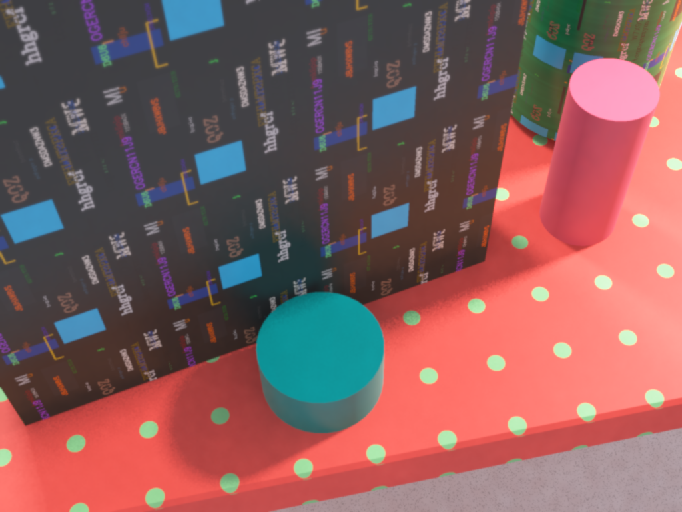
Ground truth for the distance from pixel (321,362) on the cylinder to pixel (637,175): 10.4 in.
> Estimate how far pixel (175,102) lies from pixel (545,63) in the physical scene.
A string stretched from pixel (545,63) to pixel (175,102) would measure 11.4 in.
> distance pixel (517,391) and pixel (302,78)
Straight-line distance, pixel (517,391) to pixel (302,78): 9.2 in.
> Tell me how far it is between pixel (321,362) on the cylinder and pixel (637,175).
Going straight from pixel (321,362) on the cylinder to pixel (637,175) covers 10.4 in.
